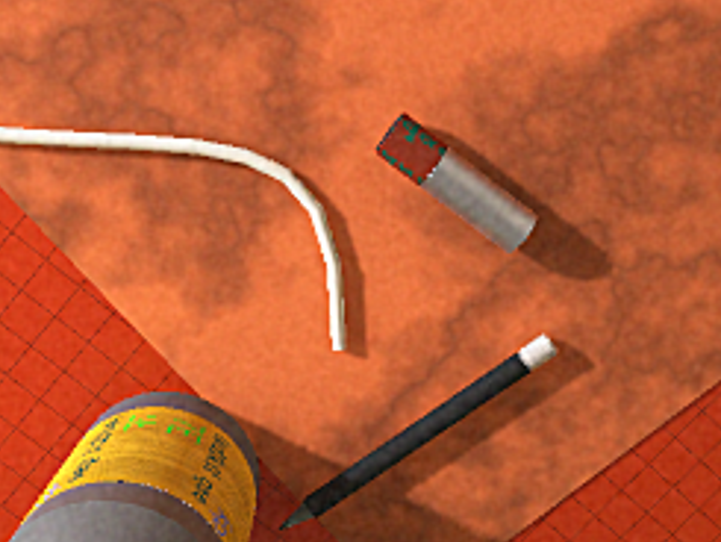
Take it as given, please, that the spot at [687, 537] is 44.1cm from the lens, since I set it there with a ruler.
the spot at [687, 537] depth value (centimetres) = 44.1
